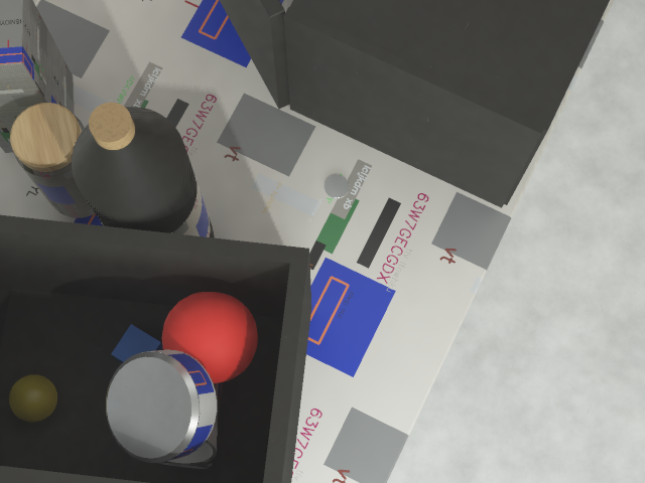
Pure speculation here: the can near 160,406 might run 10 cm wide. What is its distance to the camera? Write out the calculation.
True size ~ 8.7 cm
Endpoints: (106, 406), (217, 406)
Size in the image = 217 - 106 = 111 px
Focal length ~ 1110 px
Distance = focal length * true size / size in the image = 1110 * 8.7 / 111 = 87.0 cm
